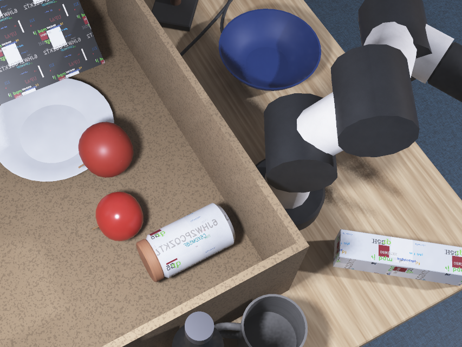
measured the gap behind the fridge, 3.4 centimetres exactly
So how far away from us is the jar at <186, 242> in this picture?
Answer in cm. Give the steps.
Real size ~ 13.3 cm
Edges: (143, 263), (229, 220)
Size in pixels = sqrt((229 - 143)**2 + (263 - 220)**2) = 96 px
Focal length ~ 620 px
Depth = focal length * real size / size in pixels = 620 * 13.3 / 96 = 85.9 cm
